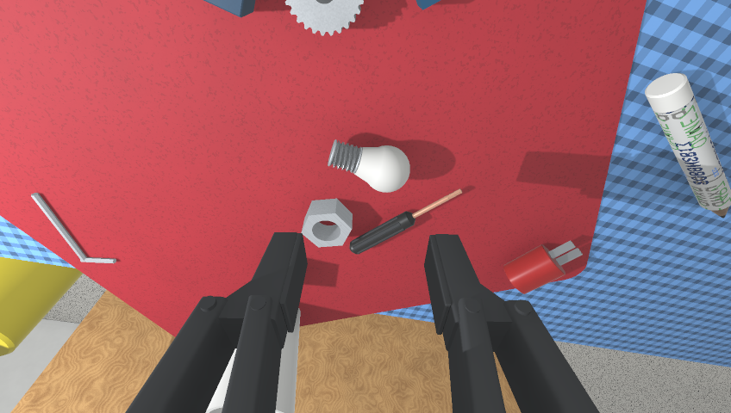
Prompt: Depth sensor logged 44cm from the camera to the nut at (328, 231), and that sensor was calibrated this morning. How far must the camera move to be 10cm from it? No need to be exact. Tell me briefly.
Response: That comes to 34cm.

